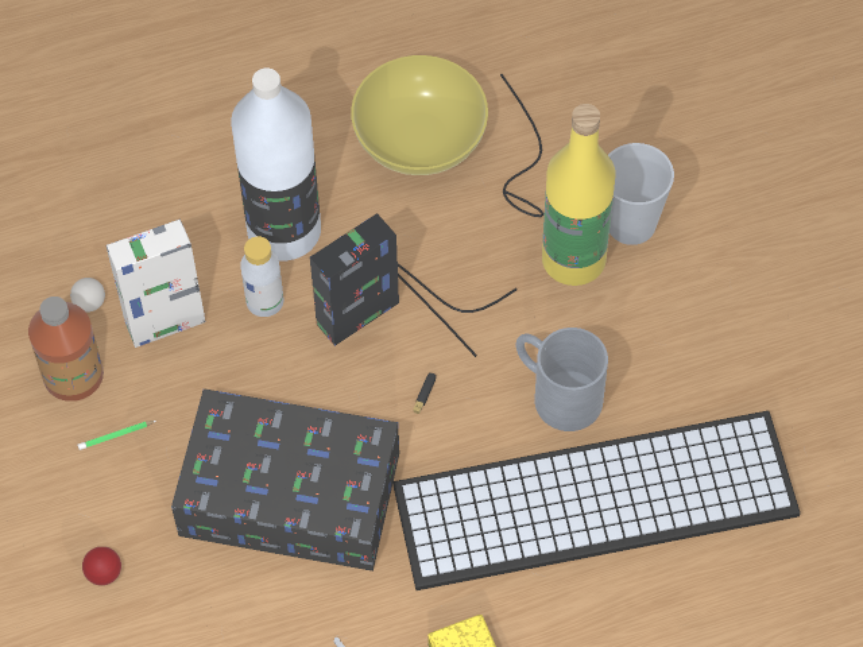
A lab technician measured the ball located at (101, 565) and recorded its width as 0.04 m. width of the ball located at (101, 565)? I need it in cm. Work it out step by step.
Real span = 4.0 cm (from the question)
There's nothing to calculate: the width is 4.0 cm.
